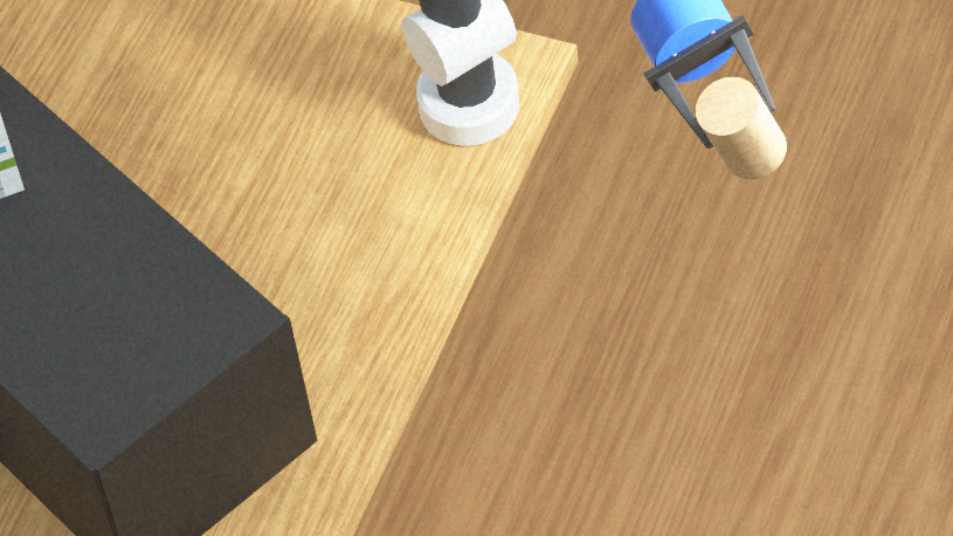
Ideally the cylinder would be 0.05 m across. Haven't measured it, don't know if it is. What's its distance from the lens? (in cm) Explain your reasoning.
Actual size ≈ 4.8 cm
Edges: (713, 145), (768, 111)
Size in pixels = √((768 - 713)² + (145 - 111)²) = 65 px
Focal length ≈ 3270 px
Depth = focal length × actual size / size in pixels = 3270 × 4.8 / 65 = 241.5 cm
